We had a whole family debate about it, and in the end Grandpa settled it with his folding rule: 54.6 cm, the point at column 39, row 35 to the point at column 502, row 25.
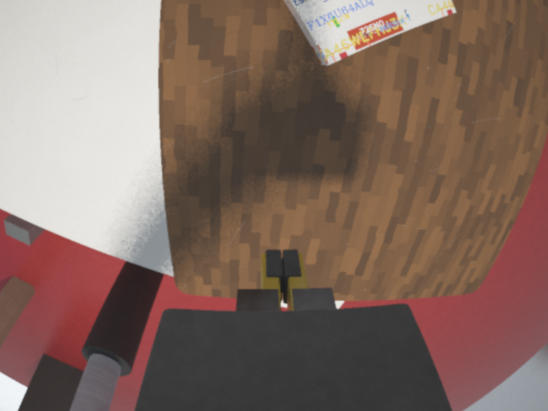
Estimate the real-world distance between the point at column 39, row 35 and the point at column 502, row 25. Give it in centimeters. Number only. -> 54.6
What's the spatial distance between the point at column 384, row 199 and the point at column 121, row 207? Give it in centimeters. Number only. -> 32.5
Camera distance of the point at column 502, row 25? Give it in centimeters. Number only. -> 22.6
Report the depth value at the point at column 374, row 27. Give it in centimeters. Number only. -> 21.6
